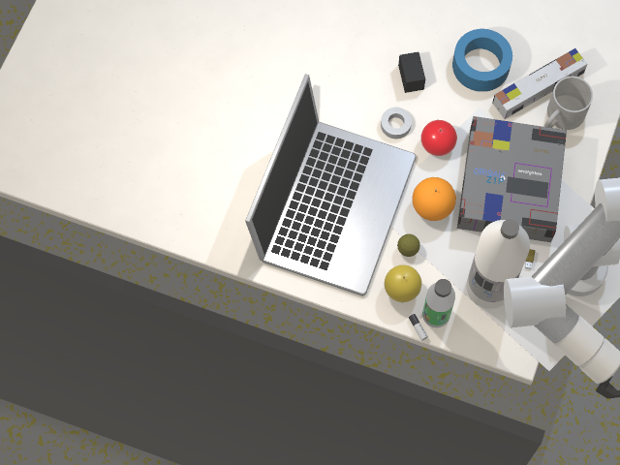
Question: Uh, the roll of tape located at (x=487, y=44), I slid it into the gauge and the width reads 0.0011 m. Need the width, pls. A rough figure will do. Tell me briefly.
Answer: Roughly 0.1 m. The 0.0011 m figure must have the wrong number or unit.

